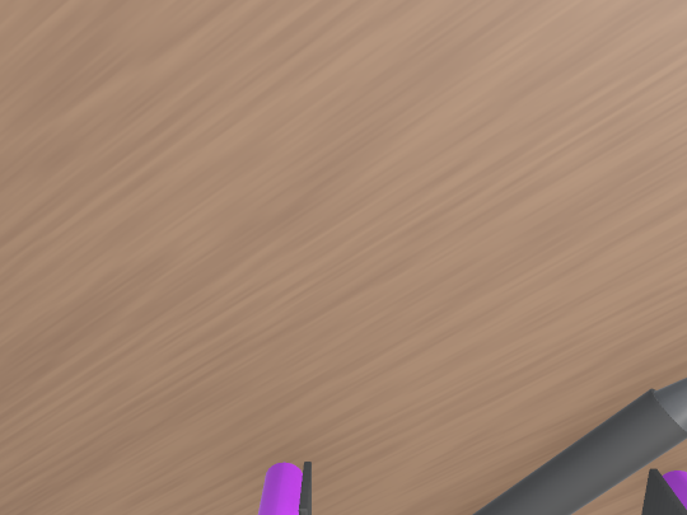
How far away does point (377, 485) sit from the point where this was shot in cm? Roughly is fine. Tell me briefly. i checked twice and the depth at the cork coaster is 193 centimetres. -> 16 centimetres, roughly.
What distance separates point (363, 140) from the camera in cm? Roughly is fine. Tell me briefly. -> Estimated at 12 centimetres.
